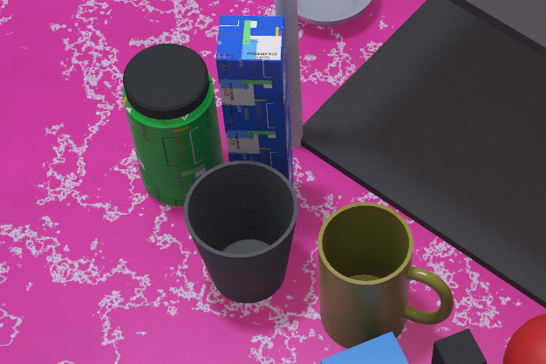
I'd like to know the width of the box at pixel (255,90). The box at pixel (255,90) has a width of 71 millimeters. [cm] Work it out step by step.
Real size ≈ 7.1 cm, as given
Answer: 7.1 cm
